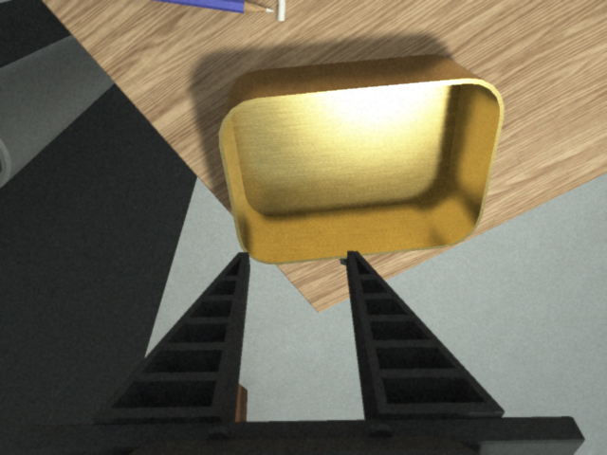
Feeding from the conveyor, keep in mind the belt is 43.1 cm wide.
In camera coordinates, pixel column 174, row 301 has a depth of 176.4 cm.
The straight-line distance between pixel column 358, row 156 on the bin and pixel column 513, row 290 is 174.8 cm.
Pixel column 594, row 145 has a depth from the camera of 44.8 cm.
